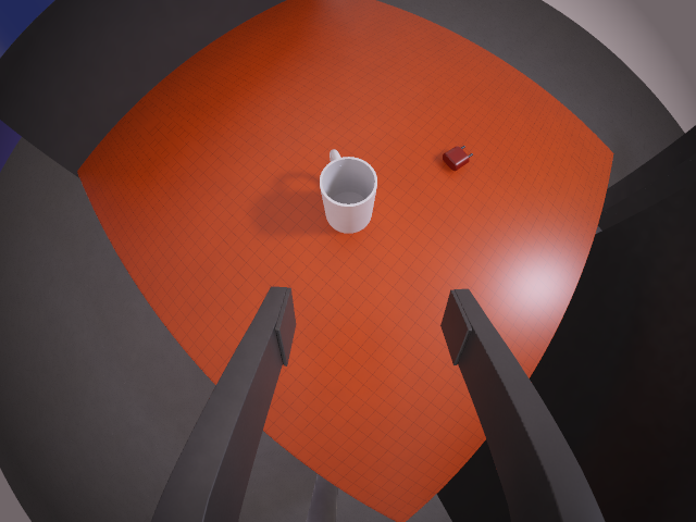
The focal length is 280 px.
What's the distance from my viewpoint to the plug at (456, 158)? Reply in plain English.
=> About 41.2 centimeters.
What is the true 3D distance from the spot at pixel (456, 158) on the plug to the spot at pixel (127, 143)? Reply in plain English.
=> Around 67.9 centimeters.
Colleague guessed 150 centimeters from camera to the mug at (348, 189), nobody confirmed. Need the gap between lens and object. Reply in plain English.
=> Depth: 40.9 centimeters.
